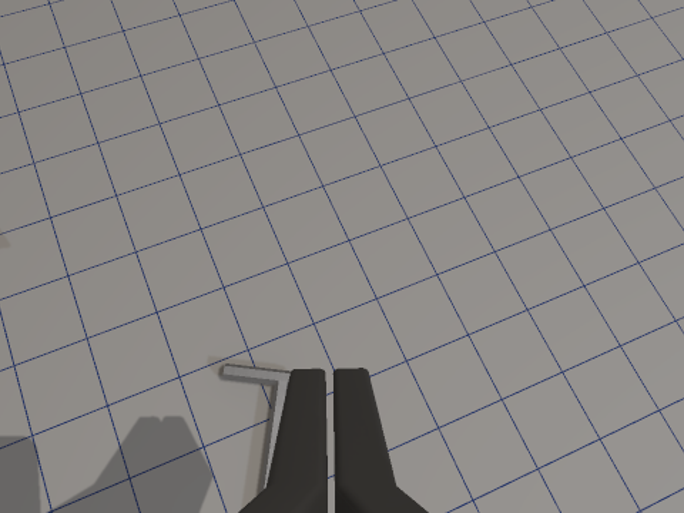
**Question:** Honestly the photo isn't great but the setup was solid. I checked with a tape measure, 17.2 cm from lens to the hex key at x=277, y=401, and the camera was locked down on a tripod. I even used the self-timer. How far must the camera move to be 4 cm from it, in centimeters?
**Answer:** 13.2

